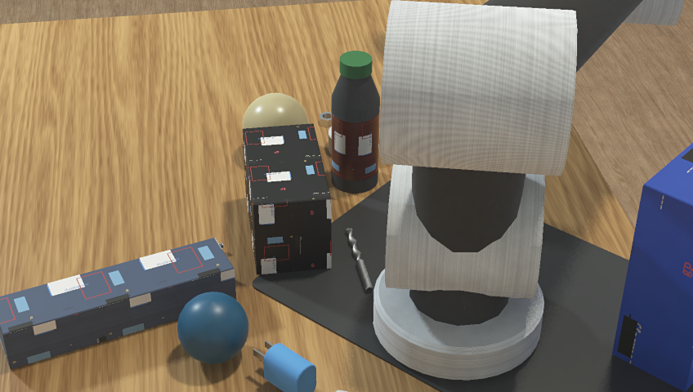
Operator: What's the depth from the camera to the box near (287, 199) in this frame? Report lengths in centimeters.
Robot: 99.5
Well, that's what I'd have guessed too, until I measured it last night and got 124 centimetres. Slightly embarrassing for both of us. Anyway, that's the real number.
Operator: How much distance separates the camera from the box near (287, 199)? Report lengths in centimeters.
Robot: 124
